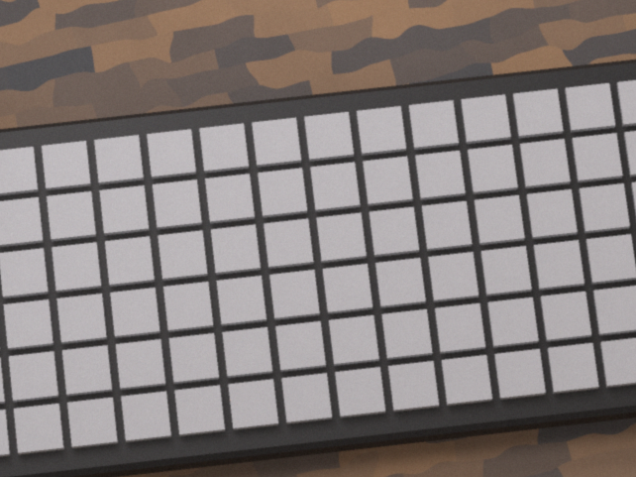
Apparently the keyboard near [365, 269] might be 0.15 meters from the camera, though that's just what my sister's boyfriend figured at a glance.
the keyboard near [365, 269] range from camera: 1.32 meters.
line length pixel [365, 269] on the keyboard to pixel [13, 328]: 0.13 meters.
